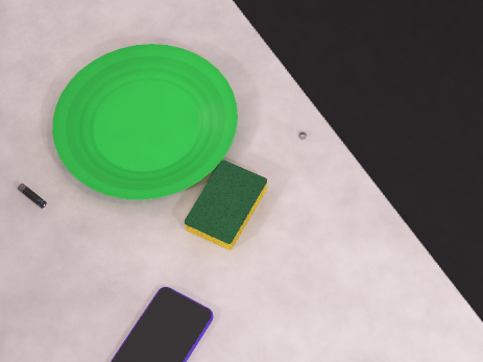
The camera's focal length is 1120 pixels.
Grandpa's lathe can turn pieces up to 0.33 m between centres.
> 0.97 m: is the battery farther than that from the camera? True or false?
True
